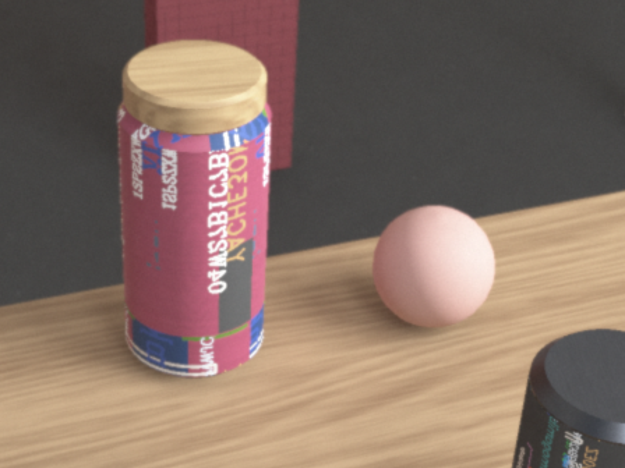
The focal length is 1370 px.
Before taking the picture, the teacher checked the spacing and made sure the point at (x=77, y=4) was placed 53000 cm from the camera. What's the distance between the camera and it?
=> 53000 cm can't be right. It looks like about 299.7 cm.
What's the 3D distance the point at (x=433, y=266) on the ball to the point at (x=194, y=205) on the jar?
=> 12.2 cm.
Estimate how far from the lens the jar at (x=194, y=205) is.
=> 55.2 cm.
